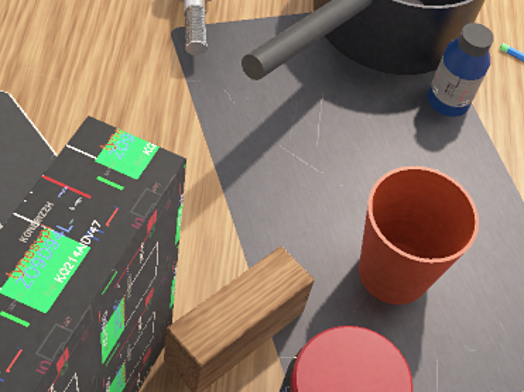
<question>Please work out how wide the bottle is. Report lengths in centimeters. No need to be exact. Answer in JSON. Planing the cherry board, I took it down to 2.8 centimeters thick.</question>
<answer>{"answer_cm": 4}</answer>
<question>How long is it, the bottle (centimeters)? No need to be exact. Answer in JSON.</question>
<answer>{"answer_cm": 9}</answer>
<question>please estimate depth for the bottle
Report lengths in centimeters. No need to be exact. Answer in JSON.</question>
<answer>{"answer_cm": 82}</answer>
